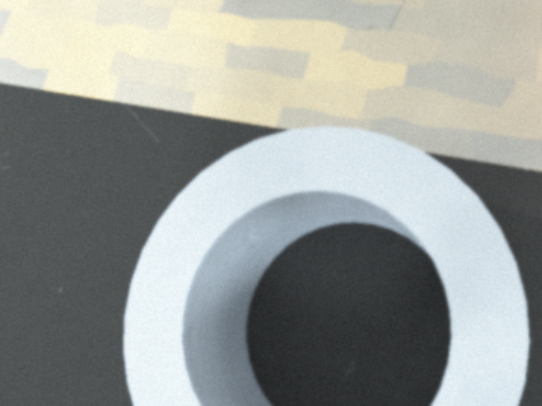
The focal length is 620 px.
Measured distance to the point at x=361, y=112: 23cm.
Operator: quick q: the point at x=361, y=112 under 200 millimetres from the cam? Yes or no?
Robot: no
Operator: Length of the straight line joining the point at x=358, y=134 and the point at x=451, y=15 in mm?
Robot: 81 millimetres
